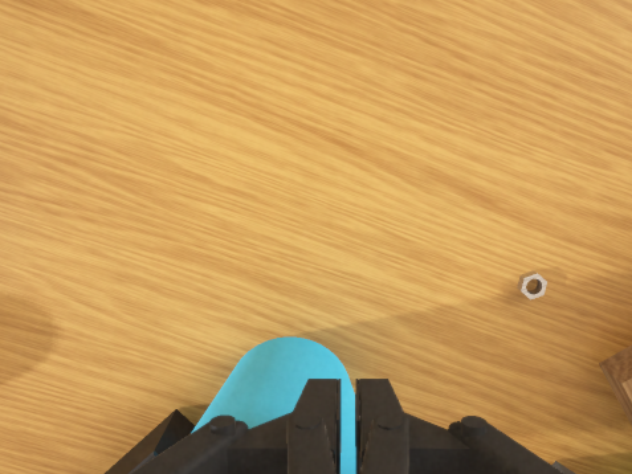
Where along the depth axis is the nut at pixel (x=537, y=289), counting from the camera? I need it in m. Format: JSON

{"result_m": 0.22}

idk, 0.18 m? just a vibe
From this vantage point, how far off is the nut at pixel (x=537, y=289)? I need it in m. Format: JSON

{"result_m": 0.22}

